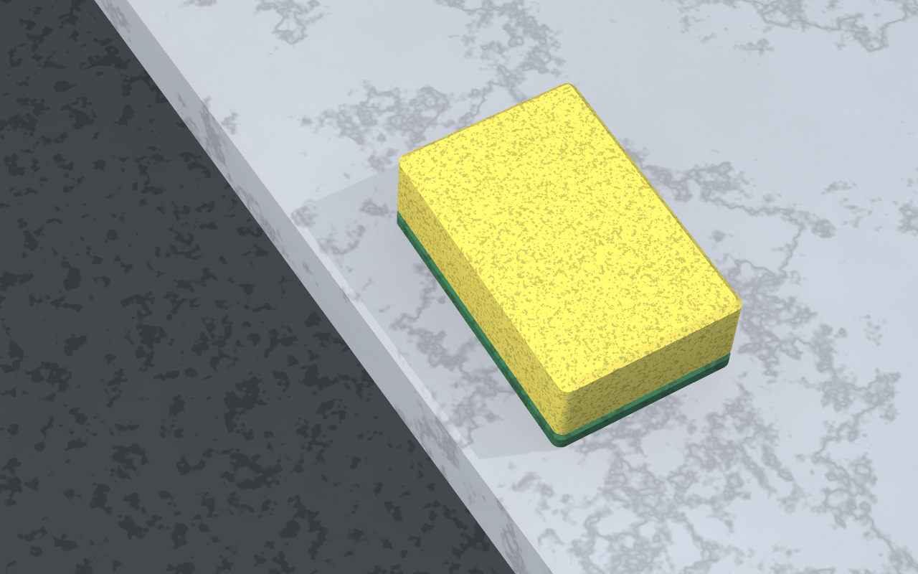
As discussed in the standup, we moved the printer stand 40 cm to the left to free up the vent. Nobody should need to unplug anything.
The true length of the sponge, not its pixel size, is 9.8 cm.
